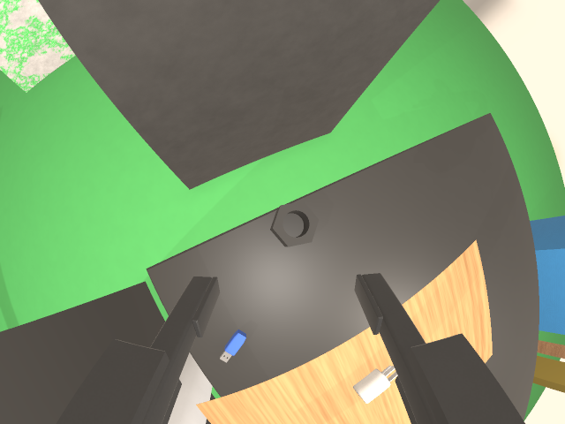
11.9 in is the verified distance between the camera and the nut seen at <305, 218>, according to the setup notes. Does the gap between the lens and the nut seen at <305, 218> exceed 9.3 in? yes
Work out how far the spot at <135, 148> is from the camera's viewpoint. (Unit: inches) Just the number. 47.6
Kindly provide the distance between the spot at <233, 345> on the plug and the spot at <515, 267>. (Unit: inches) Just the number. 27.5
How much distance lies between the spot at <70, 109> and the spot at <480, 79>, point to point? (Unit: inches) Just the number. 173.2
